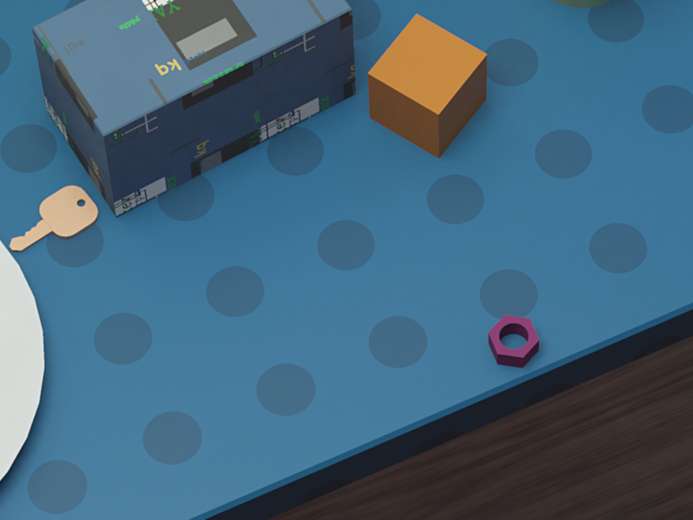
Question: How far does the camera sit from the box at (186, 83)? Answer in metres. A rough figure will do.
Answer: 1.6 m

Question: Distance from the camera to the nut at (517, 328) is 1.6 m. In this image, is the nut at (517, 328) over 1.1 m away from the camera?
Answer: yes

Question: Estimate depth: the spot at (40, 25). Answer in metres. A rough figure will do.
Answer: 1.6 m

